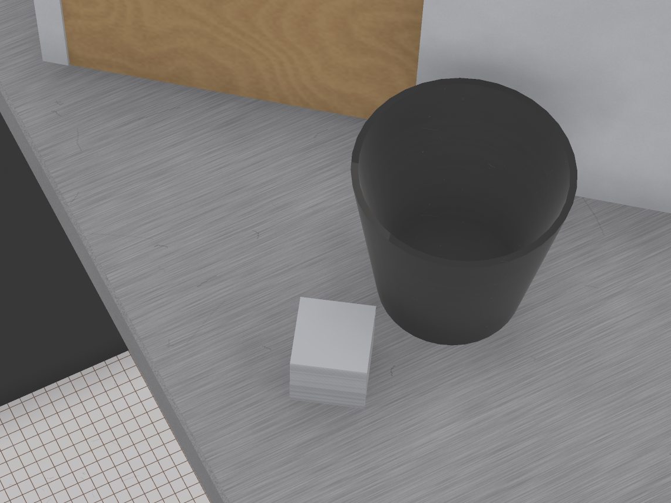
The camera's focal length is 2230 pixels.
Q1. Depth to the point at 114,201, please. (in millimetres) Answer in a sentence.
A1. That's 989 millimetres.

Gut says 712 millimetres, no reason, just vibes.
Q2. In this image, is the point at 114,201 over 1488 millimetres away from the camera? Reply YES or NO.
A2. NO

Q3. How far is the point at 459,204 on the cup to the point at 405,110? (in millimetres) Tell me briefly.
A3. Approximately 71 millimetres.

